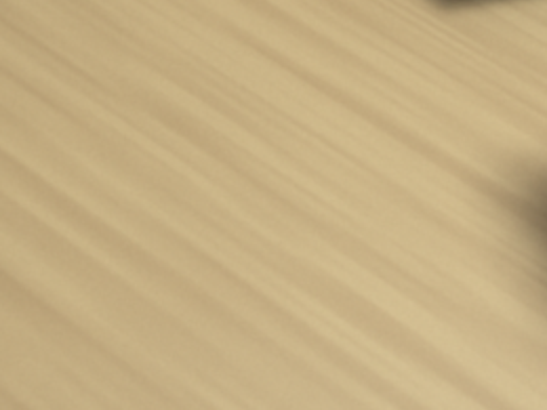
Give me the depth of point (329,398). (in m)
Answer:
0.122
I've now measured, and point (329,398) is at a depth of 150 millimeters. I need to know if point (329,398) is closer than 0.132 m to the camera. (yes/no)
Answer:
no
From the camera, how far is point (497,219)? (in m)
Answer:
0.178
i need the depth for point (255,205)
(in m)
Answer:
0.178
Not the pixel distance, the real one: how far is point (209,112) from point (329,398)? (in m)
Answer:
0.081
